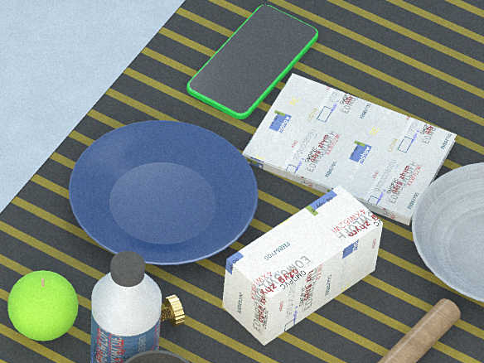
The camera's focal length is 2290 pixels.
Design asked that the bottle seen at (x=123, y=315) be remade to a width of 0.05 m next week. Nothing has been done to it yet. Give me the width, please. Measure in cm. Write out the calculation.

Depth ~ 201.7 cm
Edge pixels: (91, 310), (160, 312)
Size in pixels = sqrt((160 - 91)**2 + (312 - 310)**2) = 69 px
Actual size = depth * size in pixels / focal length = 201.7 * 69 / 2290 = 6.1 cm
